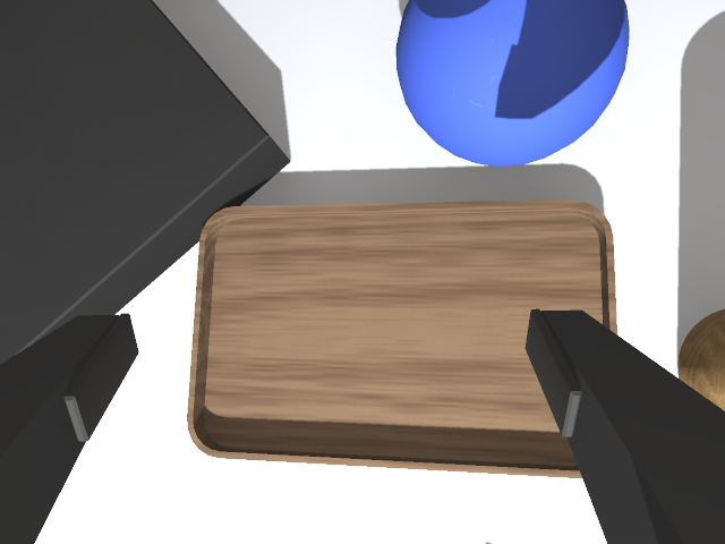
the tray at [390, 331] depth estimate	19.6cm
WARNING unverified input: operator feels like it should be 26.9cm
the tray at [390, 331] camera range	19.6cm
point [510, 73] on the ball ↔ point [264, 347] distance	12cm
